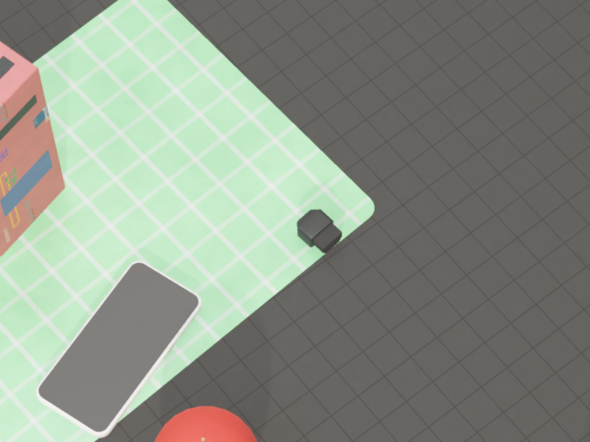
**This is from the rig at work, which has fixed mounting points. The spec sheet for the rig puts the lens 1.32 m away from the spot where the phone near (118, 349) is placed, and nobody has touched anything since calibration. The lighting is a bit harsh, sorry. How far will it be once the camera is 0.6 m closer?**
0.72 m.

